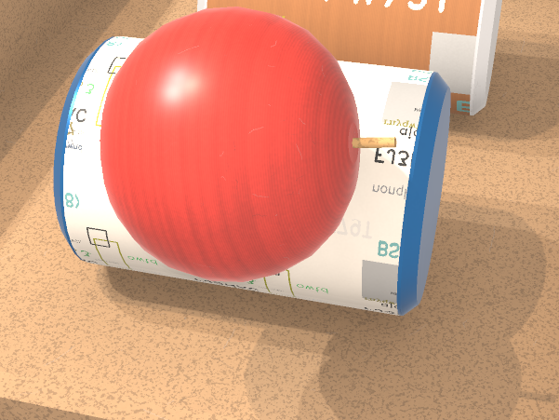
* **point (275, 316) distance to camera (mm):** 353
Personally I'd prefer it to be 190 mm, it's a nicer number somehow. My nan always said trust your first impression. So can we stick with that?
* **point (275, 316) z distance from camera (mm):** 353
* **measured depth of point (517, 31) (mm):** 504
